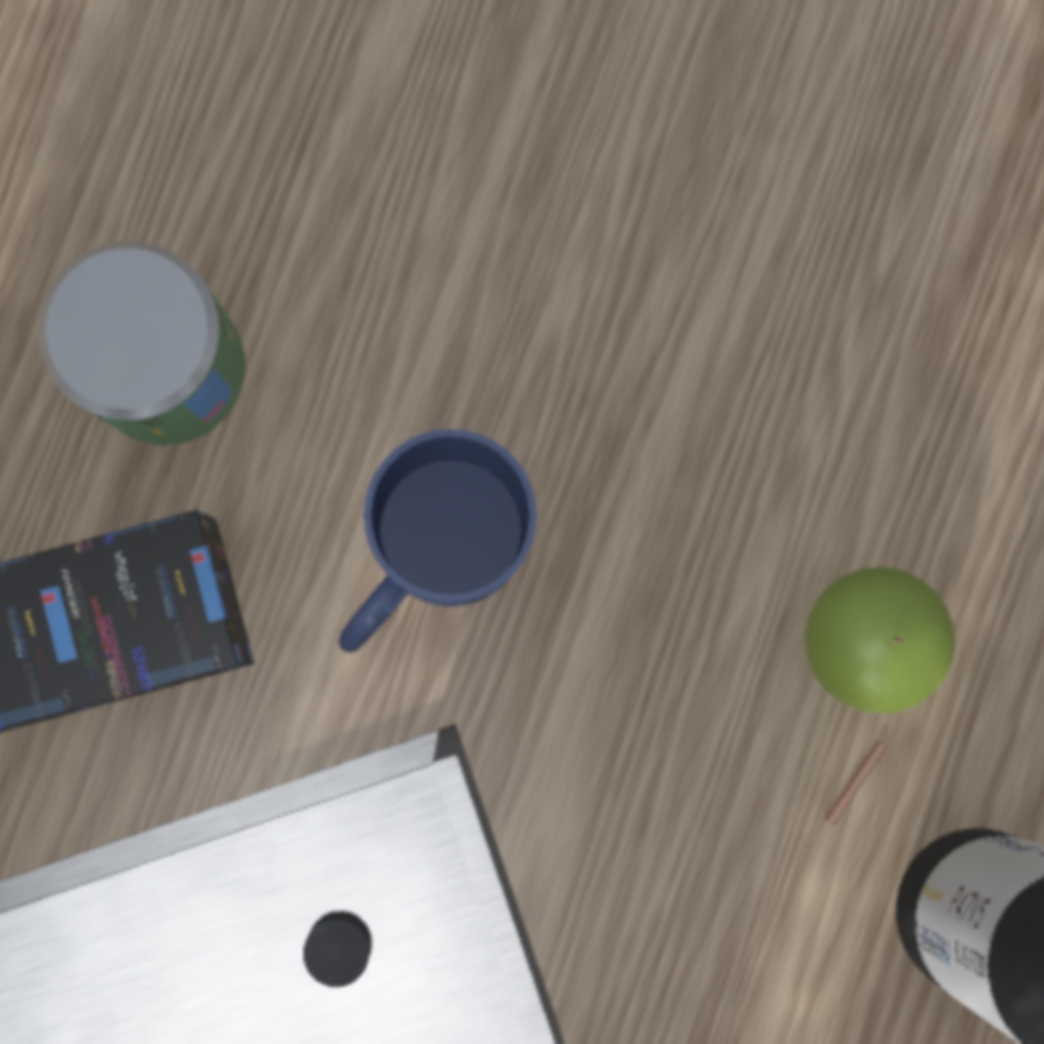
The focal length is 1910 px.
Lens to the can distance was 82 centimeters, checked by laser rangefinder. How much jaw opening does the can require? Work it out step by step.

Depth ≈ 82.0 cm (given)
Edge pixels: (83, 405), (204, 283)
Span in the image = √((204 - 83)² + (405 - 283)²) = 172 px
True span = depth · span in the image / focal length = 82.0 · 172 / 1910 = 7.4 cm
